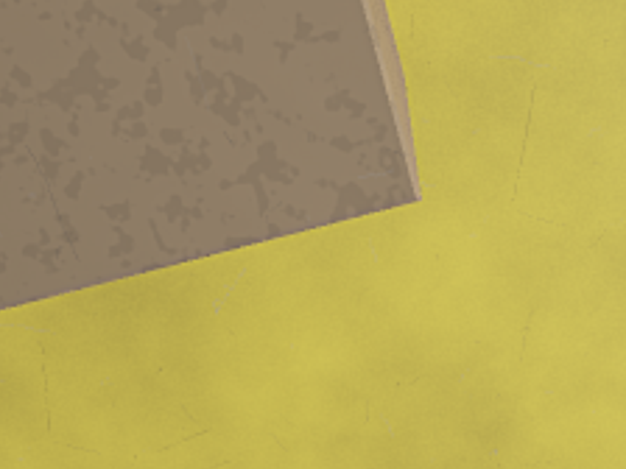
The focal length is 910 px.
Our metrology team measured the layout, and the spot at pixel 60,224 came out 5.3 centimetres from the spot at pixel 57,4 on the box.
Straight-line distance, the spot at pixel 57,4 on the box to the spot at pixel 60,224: 5.3 centimetres.
